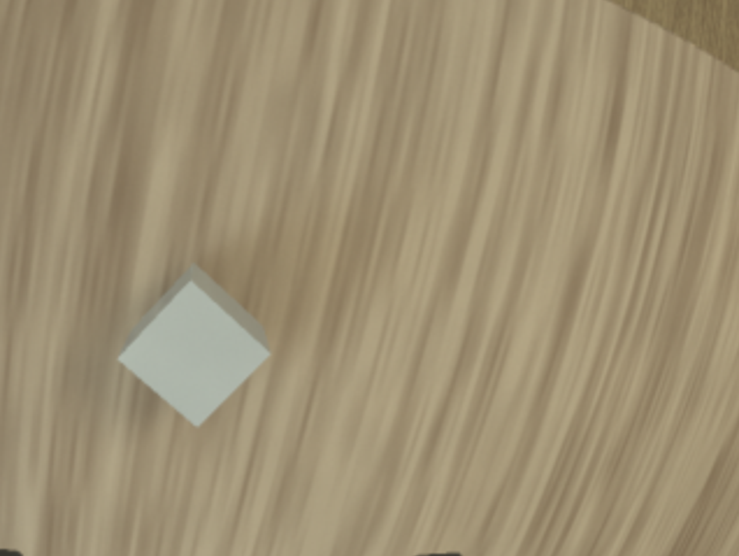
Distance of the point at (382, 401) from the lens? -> 0.223 m
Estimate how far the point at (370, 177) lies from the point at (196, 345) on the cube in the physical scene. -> 0.08 m
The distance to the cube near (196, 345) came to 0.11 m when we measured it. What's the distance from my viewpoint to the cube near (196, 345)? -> 0.11 m
